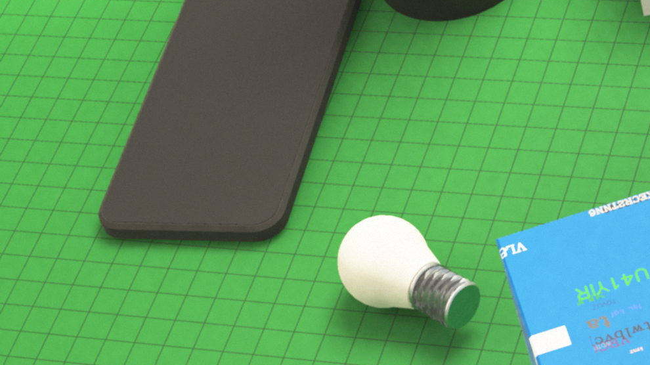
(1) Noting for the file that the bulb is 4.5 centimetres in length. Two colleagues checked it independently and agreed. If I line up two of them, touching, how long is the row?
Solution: That would be 9 centimetres.
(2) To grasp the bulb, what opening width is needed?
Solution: 2.3 centimetres
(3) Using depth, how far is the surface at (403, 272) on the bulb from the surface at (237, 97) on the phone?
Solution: Straight line: 12 centimetres.
